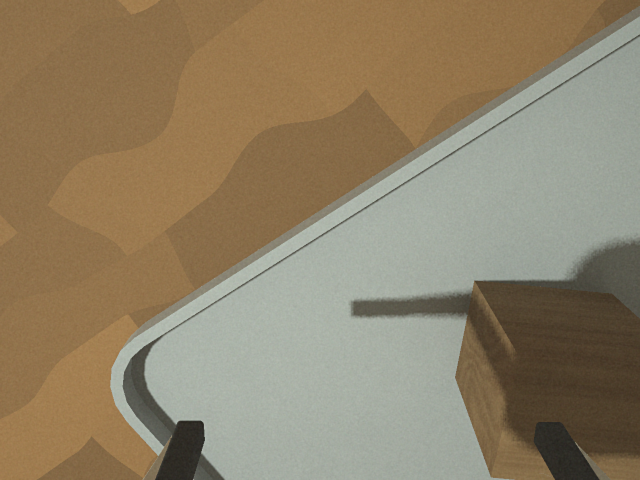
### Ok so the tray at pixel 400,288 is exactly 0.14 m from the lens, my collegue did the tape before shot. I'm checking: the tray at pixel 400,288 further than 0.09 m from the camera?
yes

